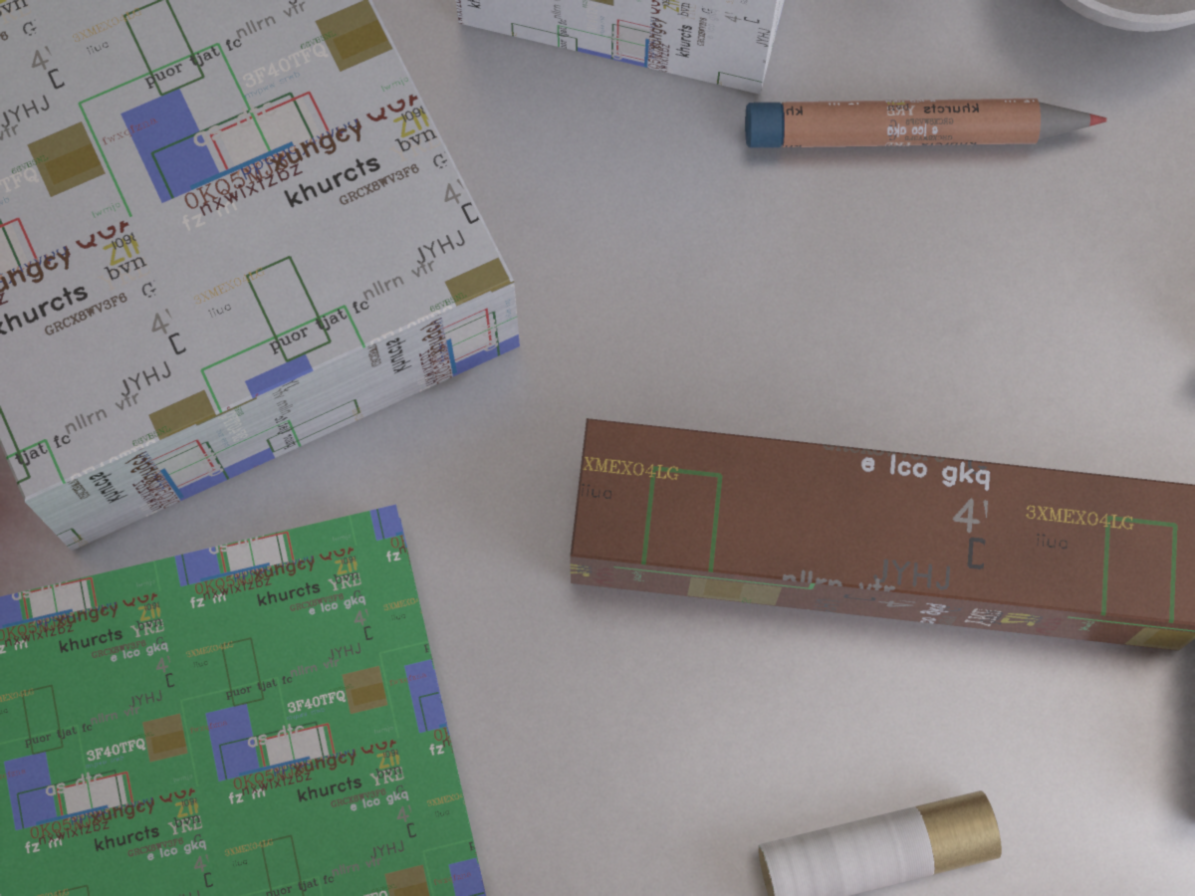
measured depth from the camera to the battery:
25.5 inches
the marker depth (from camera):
28.4 inches
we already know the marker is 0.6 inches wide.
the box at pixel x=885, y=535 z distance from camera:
26.9 inches
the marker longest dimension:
4.9 inches
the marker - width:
0.6 inches
